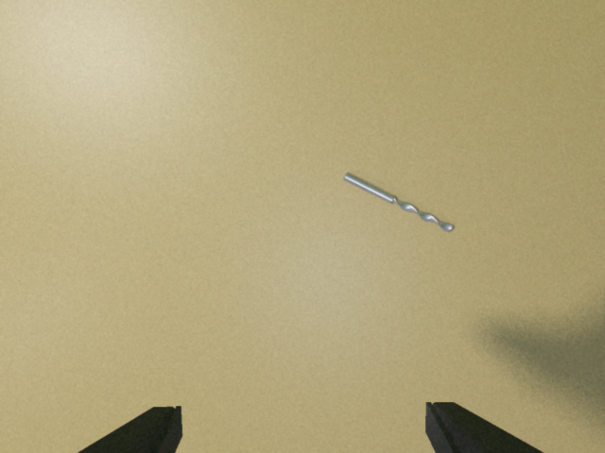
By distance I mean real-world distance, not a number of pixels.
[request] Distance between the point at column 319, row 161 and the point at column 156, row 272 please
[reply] approx. 12.4 centimeters
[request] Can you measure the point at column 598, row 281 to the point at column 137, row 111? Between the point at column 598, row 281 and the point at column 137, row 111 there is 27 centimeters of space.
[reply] 27 centimeters
